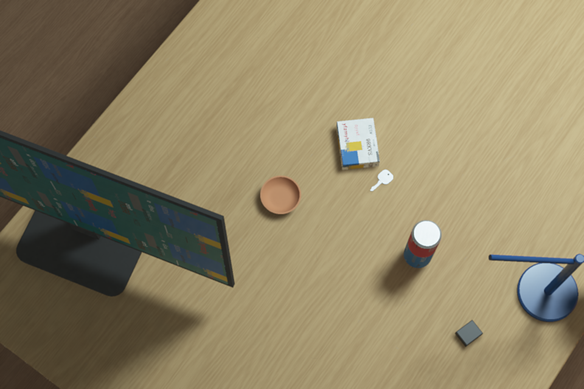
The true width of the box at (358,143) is 0.07 m.
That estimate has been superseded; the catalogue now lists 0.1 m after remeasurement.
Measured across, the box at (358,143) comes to 0.1 m.
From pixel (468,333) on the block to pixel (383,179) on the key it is 0.46 m.
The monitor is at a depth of 2.36 m.
